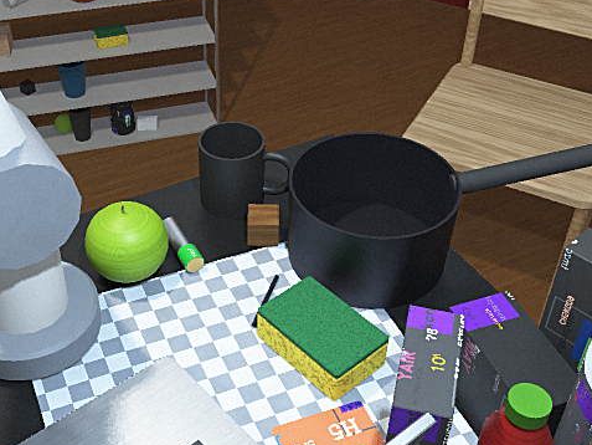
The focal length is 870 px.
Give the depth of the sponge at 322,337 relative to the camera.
Approximately 78.1 centimeters.

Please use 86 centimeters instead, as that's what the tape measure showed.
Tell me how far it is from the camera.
86 centimeters.

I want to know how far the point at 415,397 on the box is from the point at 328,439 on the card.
Approximately 23.2 centimeters.

